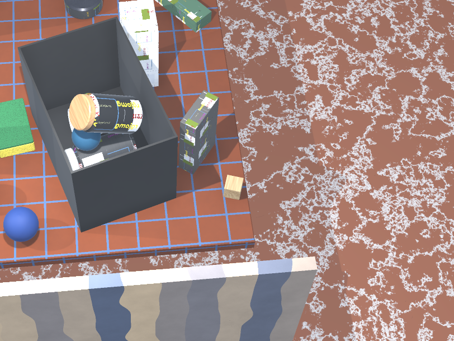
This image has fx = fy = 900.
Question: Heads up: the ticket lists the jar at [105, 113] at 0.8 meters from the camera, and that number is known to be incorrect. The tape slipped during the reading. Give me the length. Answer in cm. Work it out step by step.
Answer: Depth ~ 169.8 cm
Opposite edges: (69, 111), (142, 114)
Apparent span = sqrt((142 - 69)**2 + (114 - 111)**2) = 73 px
True span = depth * apparent span / focal length = 169.8 * 73 / 900 = 13.8 cm
